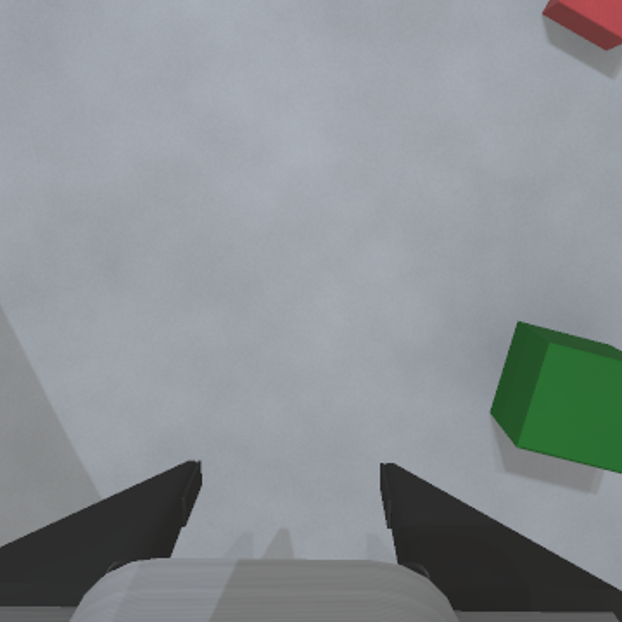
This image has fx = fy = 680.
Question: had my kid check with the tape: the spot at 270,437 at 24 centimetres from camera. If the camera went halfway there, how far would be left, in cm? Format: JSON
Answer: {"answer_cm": 12}

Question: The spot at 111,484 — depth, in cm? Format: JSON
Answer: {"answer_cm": 24.3}

